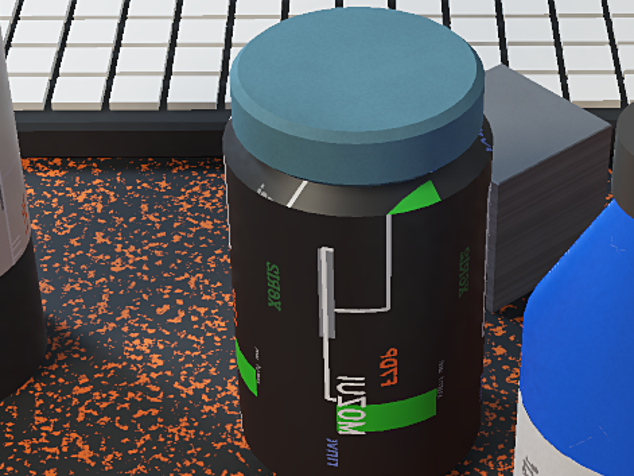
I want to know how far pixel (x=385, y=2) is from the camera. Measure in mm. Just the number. 651
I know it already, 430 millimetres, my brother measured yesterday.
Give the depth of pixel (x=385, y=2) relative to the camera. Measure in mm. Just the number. 430
